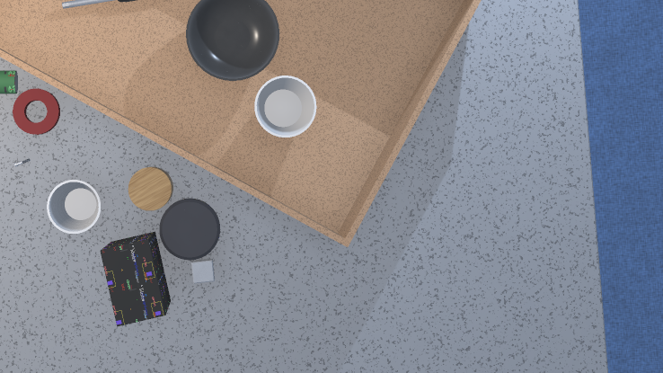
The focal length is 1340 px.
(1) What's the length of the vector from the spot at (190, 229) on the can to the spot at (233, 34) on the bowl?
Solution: ~0.28 m.
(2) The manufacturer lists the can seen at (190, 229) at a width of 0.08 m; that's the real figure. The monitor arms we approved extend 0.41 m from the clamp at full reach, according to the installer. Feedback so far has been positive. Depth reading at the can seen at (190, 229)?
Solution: ~1.78 m.
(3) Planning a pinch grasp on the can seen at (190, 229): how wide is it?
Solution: 0.08 m.
